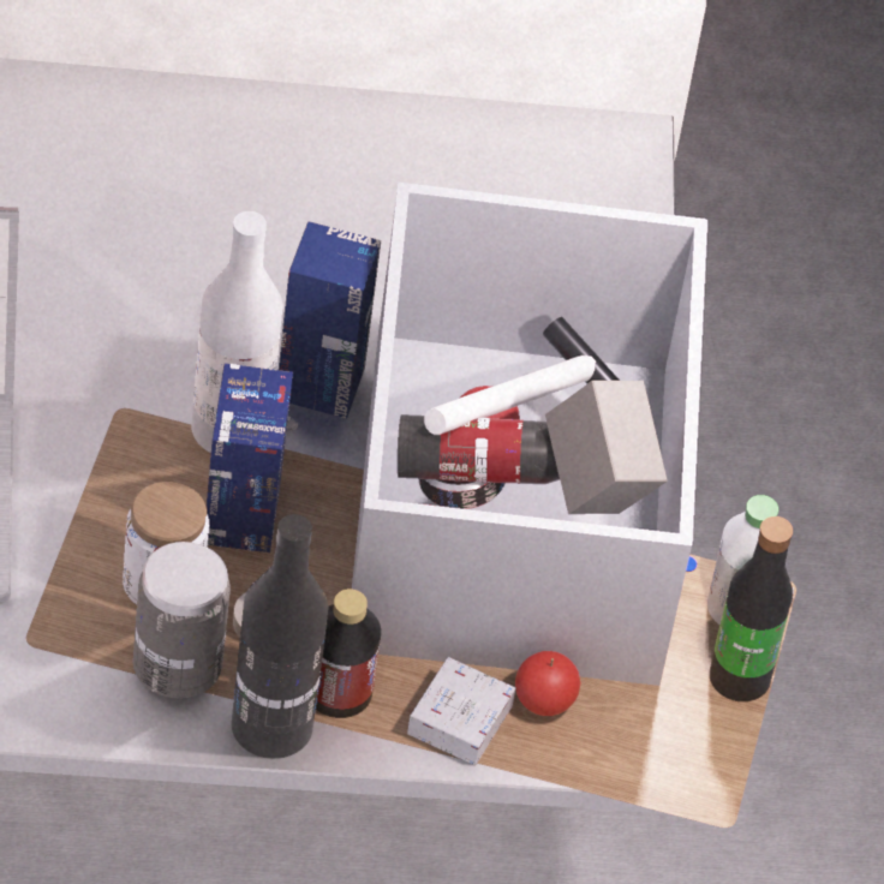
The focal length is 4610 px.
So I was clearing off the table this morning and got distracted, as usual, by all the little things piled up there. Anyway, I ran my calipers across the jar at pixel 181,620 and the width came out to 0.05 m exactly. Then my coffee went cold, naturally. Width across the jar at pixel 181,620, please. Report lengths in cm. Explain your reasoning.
Physical size: about 5.0 cm (as stated)
So the width is 5.0 cm.
